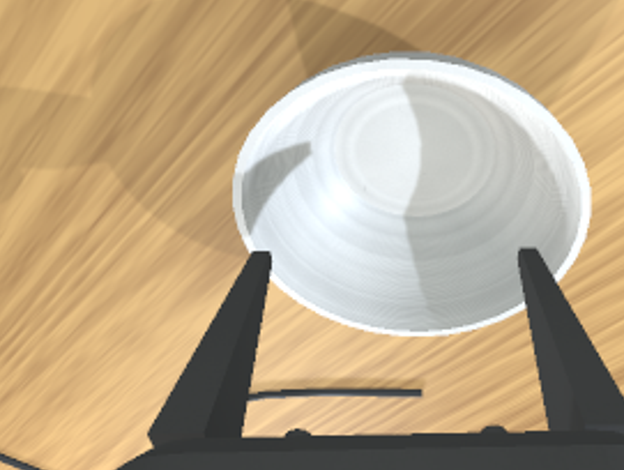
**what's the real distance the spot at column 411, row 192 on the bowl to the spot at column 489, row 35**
7.4cm

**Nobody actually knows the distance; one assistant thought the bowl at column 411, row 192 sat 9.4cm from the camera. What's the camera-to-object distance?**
22cm

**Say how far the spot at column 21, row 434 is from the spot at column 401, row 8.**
38cm

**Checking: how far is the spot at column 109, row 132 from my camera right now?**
23.4cm

